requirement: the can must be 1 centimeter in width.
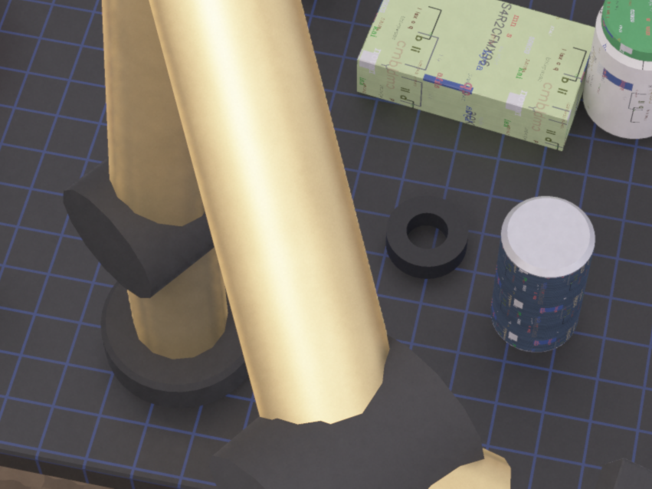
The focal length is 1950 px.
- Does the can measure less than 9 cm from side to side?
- Yes
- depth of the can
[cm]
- Approximately 135 cm
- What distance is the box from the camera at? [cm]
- Approximately 154 cm
